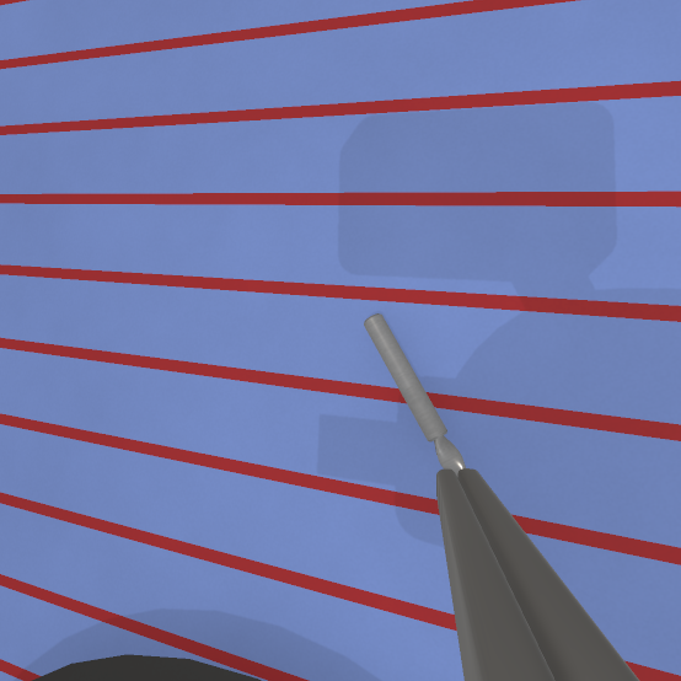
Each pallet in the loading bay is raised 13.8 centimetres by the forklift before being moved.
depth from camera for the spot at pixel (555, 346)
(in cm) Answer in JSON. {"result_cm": 12}
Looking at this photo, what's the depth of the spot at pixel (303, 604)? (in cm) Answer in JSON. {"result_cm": 13.4}
